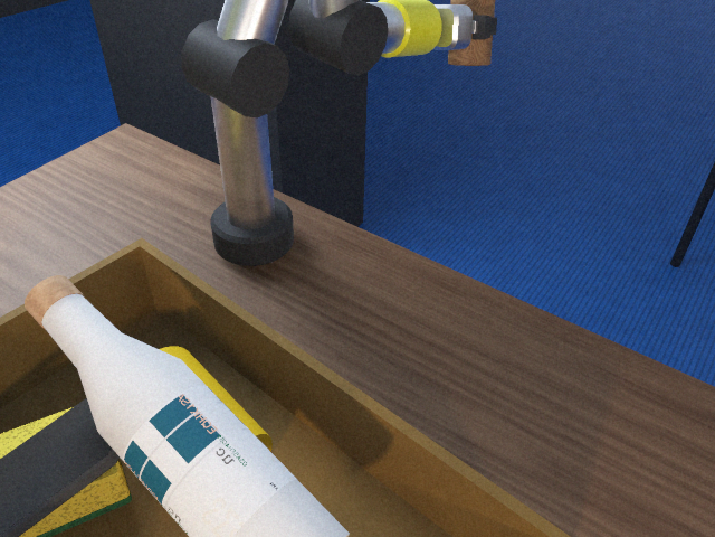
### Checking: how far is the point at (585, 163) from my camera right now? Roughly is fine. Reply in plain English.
Looks like 237cm.

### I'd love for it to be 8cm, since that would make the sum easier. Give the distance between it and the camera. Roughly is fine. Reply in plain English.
Looks like 237cm.

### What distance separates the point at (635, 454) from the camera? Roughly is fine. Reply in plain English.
Somewhere near 49cm.

